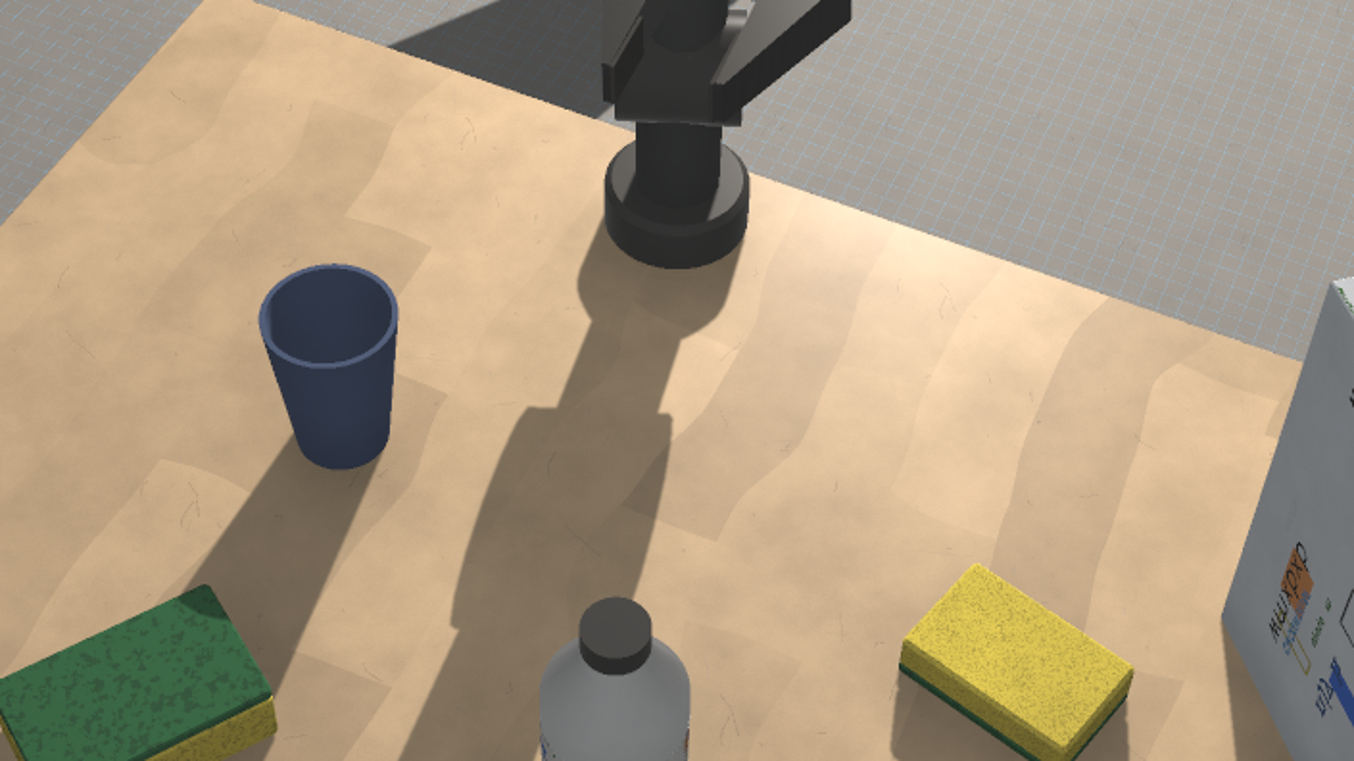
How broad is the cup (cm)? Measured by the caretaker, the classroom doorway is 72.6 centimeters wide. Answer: About 5.9 cm.
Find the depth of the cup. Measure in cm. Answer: About 125.3 cm.
